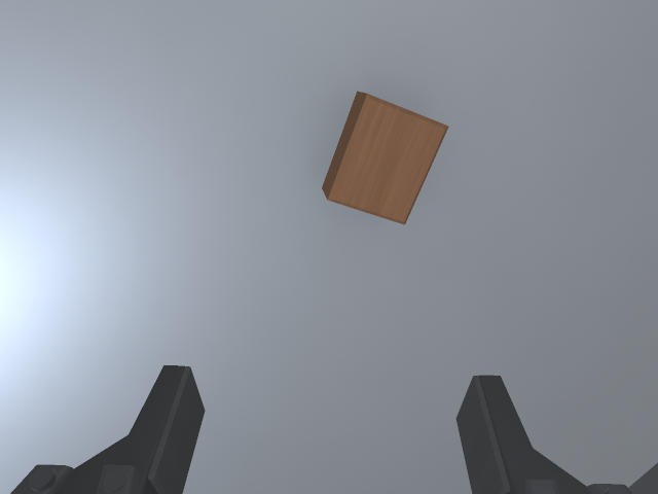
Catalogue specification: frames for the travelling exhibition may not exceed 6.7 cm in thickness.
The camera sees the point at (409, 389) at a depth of 20.4 cm.
